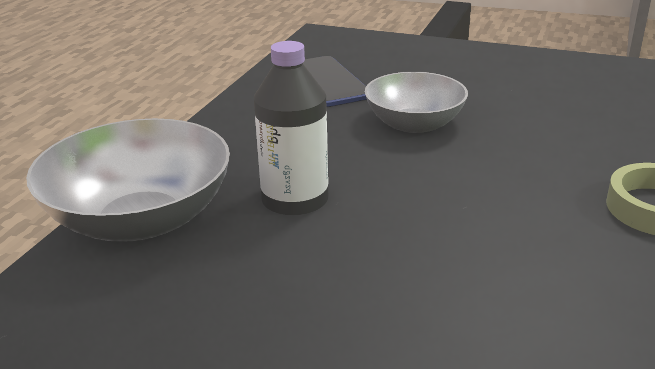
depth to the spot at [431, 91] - 899 mm.
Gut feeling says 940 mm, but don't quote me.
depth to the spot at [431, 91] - 899 mm.
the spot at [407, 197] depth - 731 mm.
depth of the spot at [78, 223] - 616 mm.
